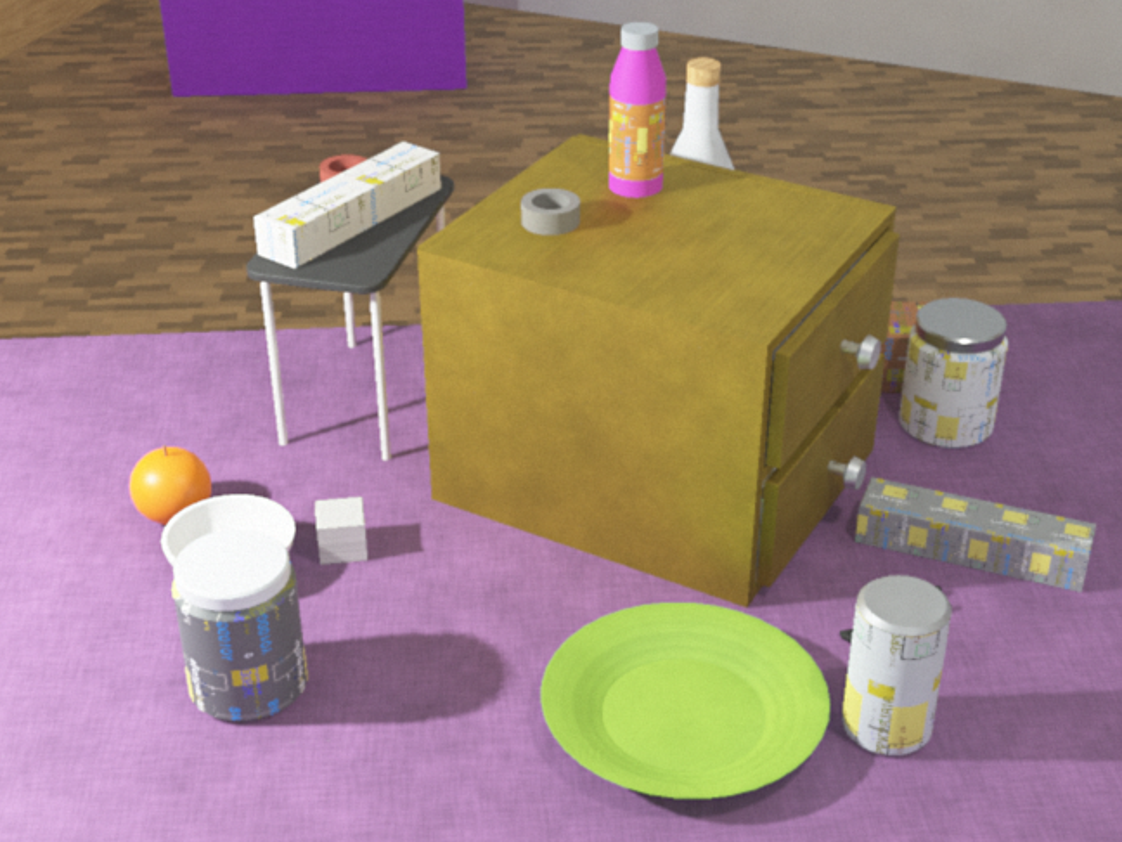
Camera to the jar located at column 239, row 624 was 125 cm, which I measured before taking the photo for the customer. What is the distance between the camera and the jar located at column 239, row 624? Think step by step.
Distance = 125.0 cm (your figure)
Answer: 125.0 cm
